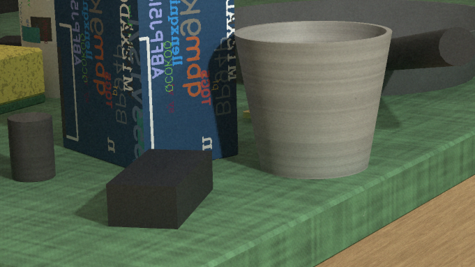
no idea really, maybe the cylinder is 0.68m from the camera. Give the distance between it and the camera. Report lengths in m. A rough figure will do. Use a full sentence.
The cylinder has a depth from the camera of 0.64m.
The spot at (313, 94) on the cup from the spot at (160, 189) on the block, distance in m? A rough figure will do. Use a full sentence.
Taking depth into account, the spot at (313, 94) on the cup and the spot at (160, 189) on the block are 0.11m apart.
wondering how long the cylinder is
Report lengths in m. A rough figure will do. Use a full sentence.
The span of the cylinder along its longest direction is 0.04m.
